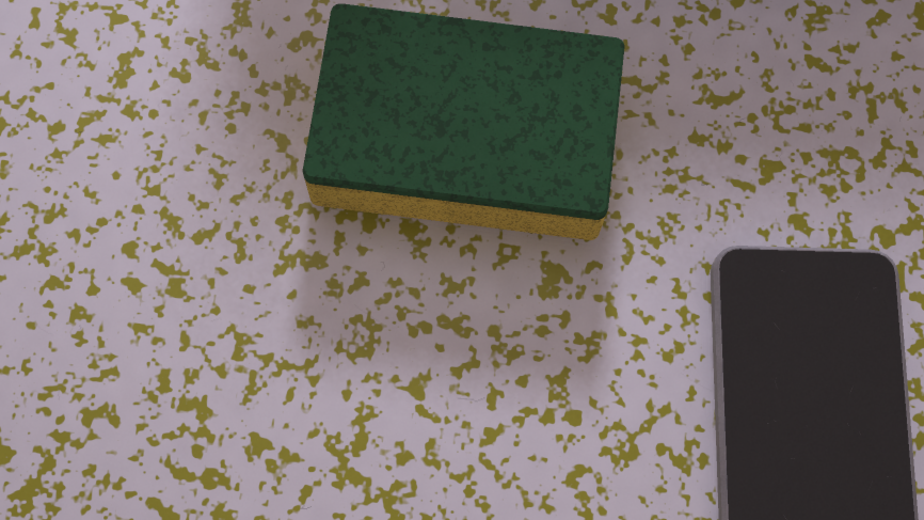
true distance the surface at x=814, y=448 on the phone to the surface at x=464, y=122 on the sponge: 7 in.
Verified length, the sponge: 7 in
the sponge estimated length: 7 in.
